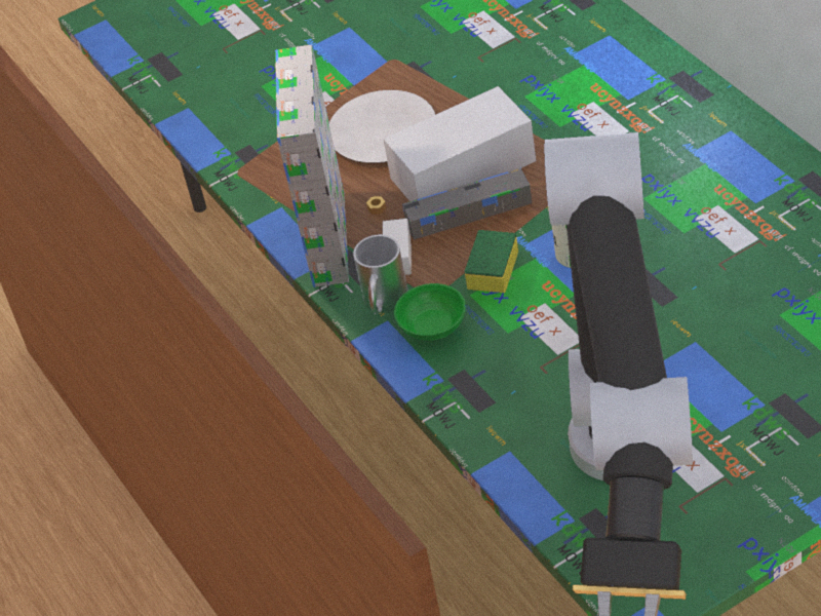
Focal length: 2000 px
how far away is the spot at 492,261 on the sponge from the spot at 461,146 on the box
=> 0.22 m
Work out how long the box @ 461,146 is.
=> 0.24 m
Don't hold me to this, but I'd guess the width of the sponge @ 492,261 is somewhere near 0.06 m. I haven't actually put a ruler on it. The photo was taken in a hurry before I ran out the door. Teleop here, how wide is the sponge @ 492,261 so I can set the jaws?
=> 0.07 m
